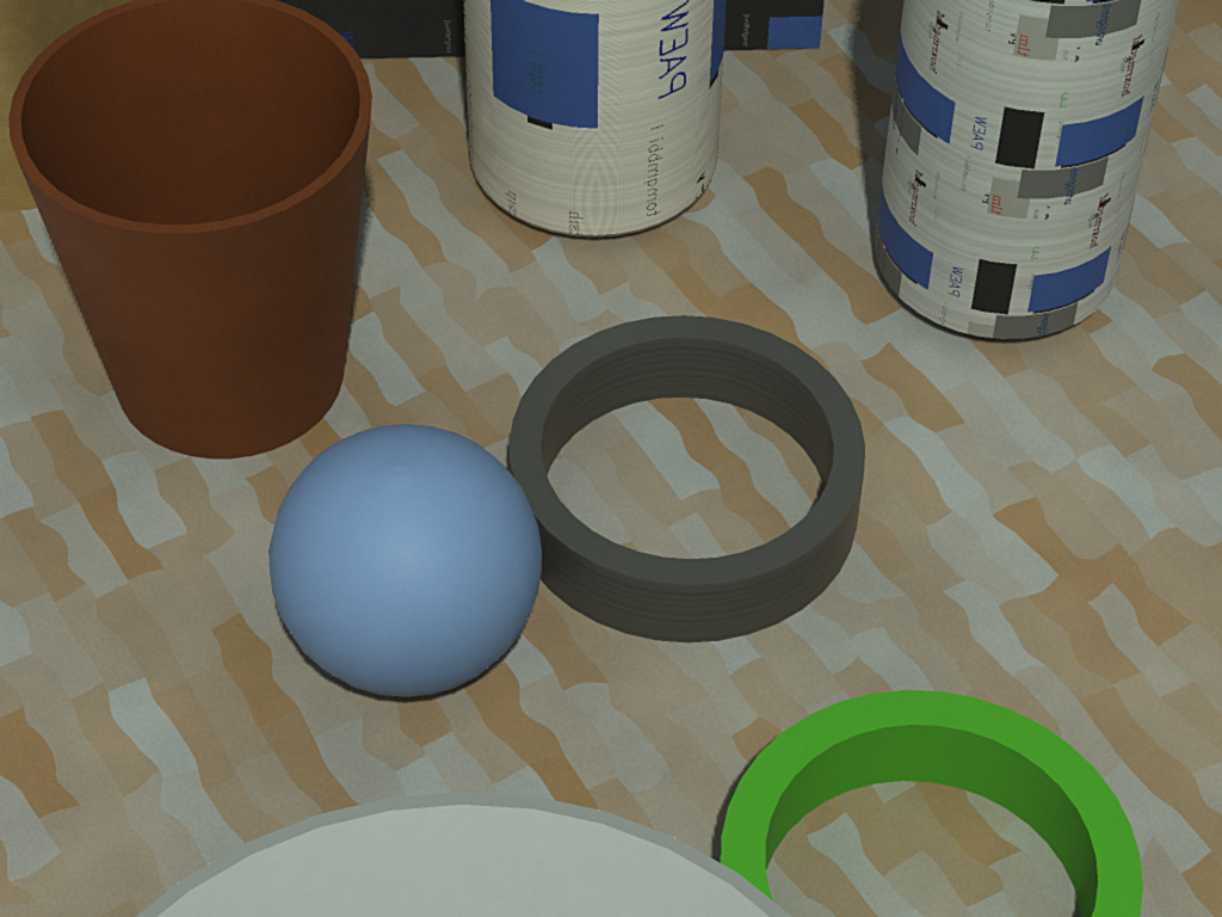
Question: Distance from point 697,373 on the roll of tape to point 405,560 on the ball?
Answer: 13.6 cm

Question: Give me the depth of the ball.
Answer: 61.1 cm

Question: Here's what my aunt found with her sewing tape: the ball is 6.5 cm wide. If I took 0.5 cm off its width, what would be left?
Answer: 6 cm

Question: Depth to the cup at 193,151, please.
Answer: 71.3 cm

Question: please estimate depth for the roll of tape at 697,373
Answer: 71.8 cm

